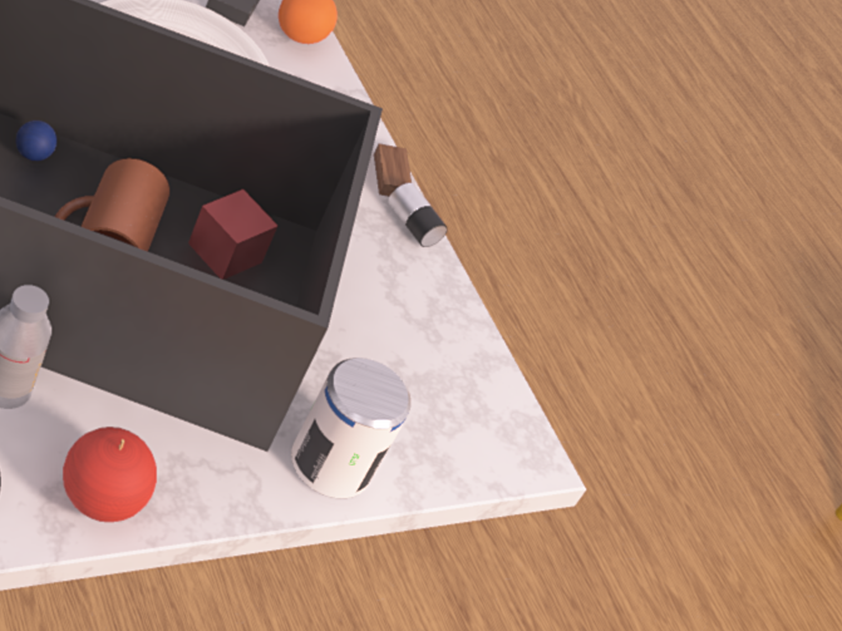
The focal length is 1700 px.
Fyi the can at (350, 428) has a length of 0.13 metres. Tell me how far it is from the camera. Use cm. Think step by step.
True span = 13.0 cm (your figure)
Endpoints: (319, 492), (383, 363)
Span in pixels = √((383 − 319)² + (492 − 363)²) = 144 px
Distance = focal length × true span ÷ span in pixels = 1700 × 13.0 ÷ 144 = 153.5 cm
